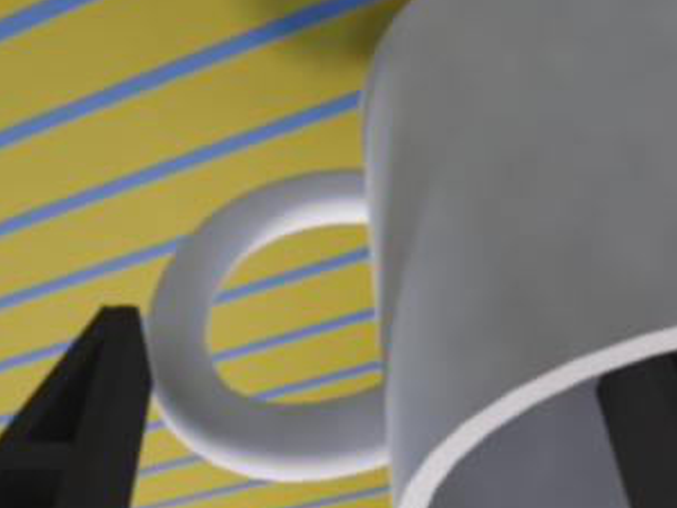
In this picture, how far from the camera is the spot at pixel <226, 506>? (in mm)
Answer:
258 mm
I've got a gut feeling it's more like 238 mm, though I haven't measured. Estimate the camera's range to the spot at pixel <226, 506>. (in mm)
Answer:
258 mm
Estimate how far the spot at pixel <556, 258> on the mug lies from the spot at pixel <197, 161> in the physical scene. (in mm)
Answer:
98 mm
